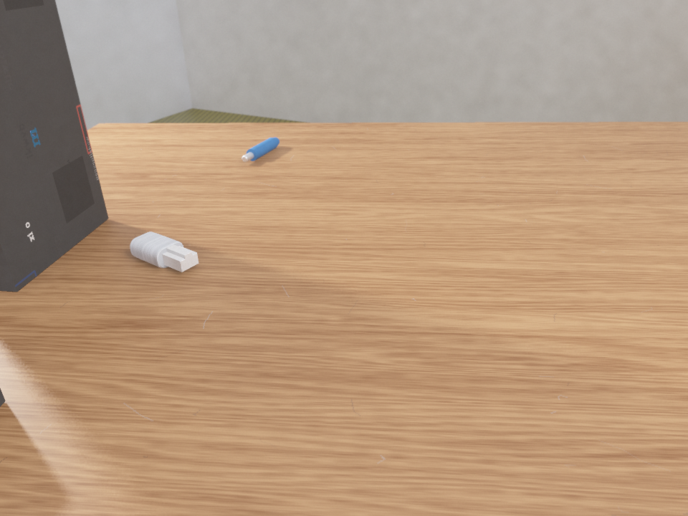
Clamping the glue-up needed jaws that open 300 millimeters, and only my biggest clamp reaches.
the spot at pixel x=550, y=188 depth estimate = 397 millimeters
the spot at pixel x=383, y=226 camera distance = 350 millimeters
